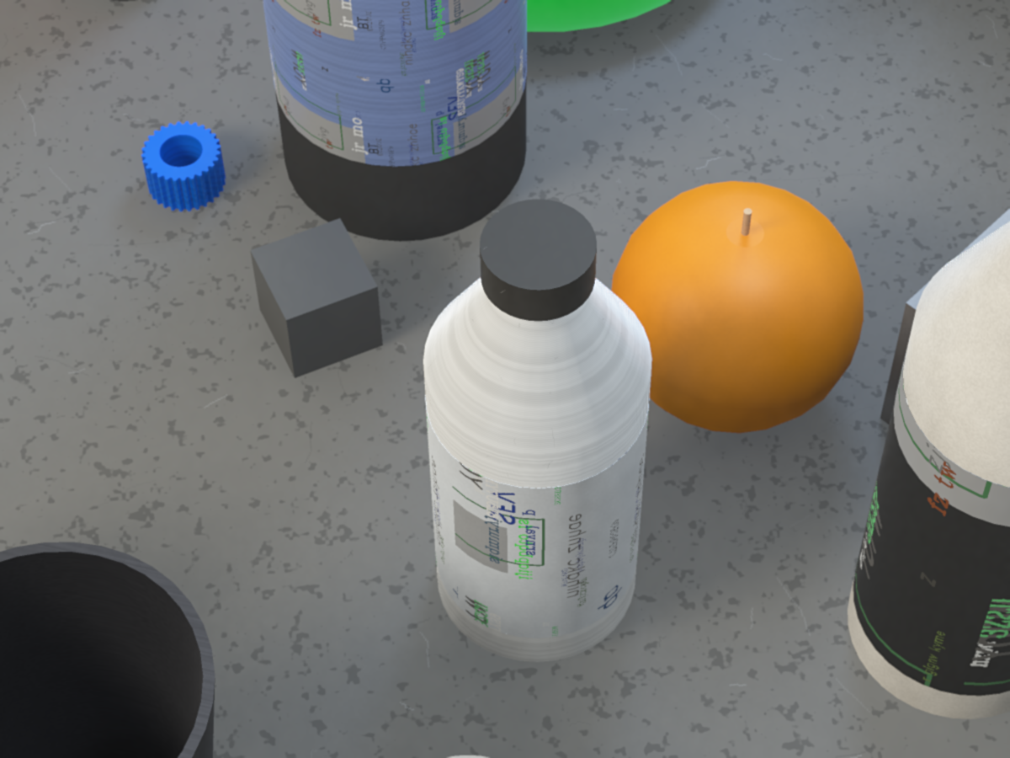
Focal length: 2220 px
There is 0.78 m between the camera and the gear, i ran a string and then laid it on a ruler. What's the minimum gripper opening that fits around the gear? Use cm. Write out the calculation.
Depth ~ 78.0 cm (your figure)
Opposite edges: (146, 174), (222, 158)
Size in pixels = sqrt((222 - 146)**2 + (174 - 158)**2) = 78 px
Real size = depth * size in pixels / focal length = 78.0 * 78 / 2220 = 2.7 cm
